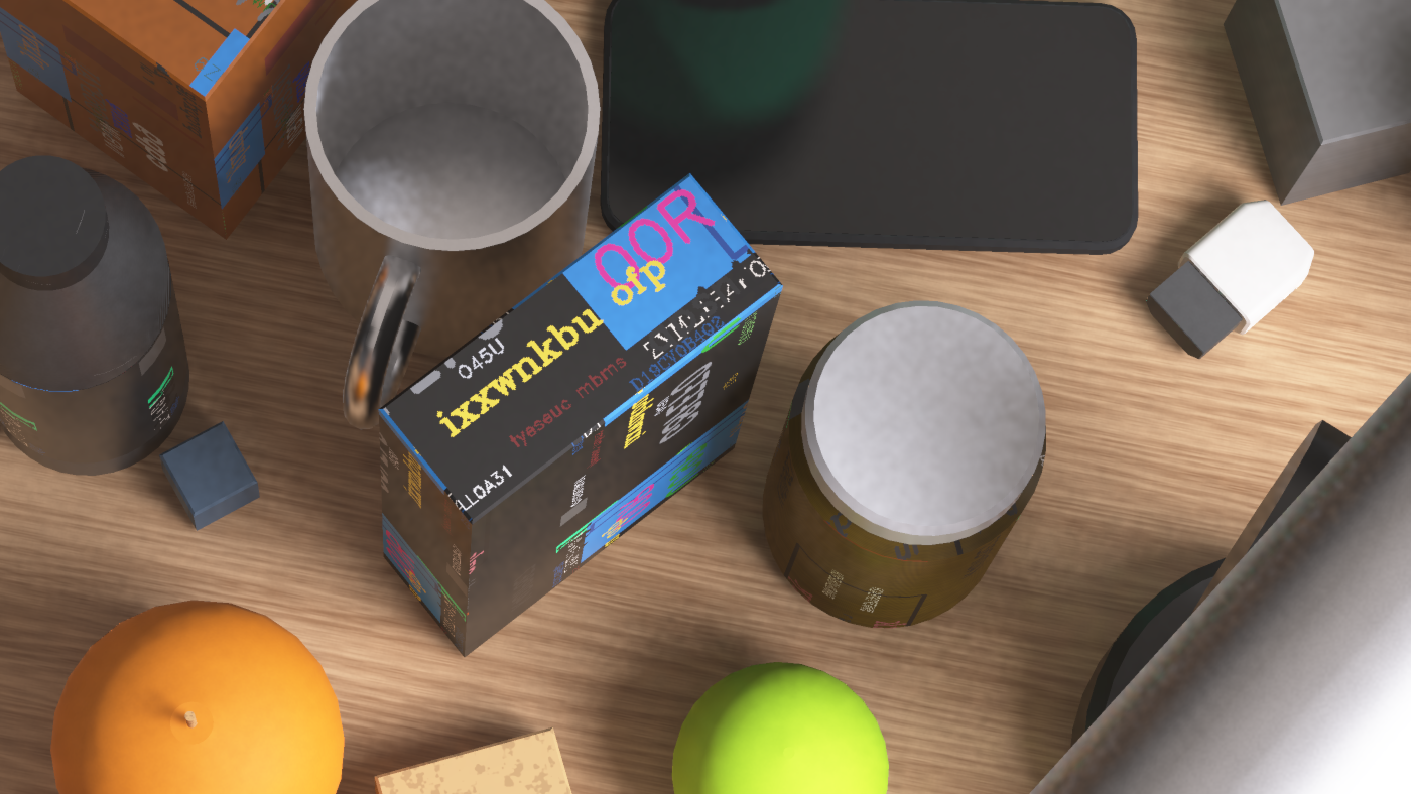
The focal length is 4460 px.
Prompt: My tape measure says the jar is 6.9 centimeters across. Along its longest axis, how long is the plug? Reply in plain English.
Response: 4.9 centimeters.

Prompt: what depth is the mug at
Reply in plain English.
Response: The camera is 132.4 centimeters from the mug.

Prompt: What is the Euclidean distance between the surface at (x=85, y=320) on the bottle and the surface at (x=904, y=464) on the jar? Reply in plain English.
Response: I get 22 centimeters.

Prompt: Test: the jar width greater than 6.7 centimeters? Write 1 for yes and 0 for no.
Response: 1

